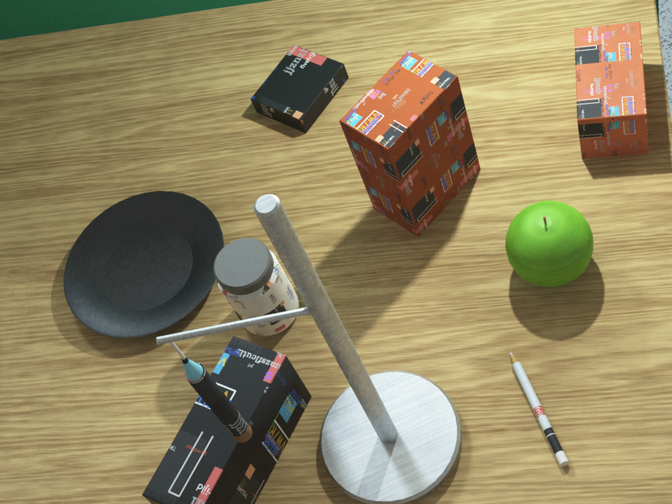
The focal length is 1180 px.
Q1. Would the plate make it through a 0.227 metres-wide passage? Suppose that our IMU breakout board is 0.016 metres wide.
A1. Yes.

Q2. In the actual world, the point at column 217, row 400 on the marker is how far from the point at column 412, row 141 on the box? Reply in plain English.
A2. Roughly 0.337 metres.

